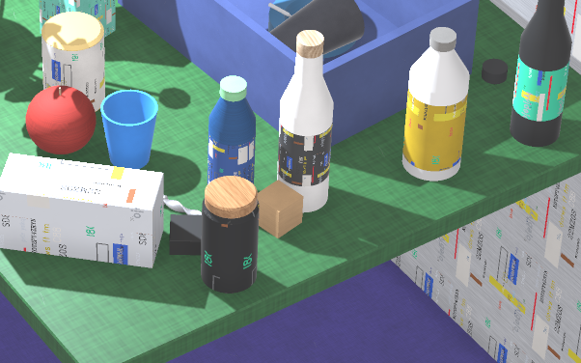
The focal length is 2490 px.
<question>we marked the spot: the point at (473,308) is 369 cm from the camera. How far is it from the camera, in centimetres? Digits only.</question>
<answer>369</answer>
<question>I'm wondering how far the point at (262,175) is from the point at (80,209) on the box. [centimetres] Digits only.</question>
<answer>26</answer>
